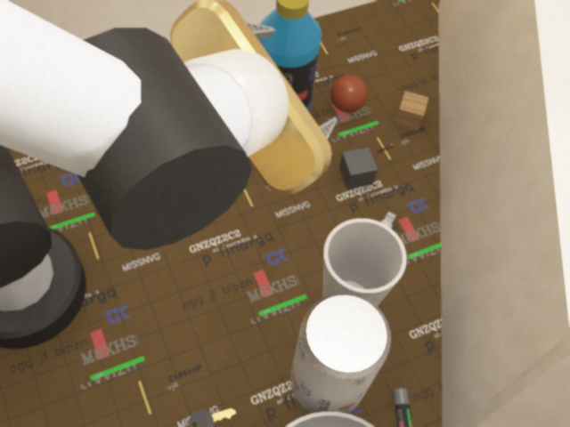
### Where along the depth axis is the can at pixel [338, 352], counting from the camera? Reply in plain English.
The scene depth at the can at pixel [338, 352] is 497 mm.

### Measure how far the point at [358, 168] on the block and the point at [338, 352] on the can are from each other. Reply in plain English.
A straight line from the point at [358, 168] on the block to the point at [338, 352] on the can would be 243 mm long.

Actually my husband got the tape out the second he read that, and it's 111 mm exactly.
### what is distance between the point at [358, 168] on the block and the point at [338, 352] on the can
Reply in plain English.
A string stretched from the point at [358, 168] on the block to the point at [338, 352] on the can would measure 111 mm.

